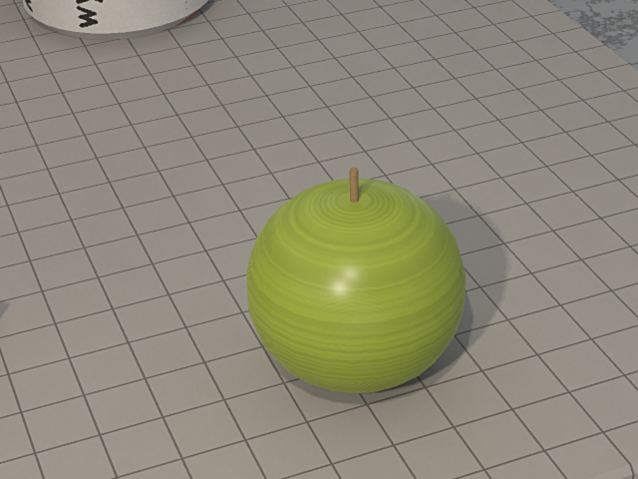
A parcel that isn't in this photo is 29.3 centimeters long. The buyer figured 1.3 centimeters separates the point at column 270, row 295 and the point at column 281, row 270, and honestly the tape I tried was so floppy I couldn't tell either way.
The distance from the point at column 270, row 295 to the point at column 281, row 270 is 0.8 centimeters.
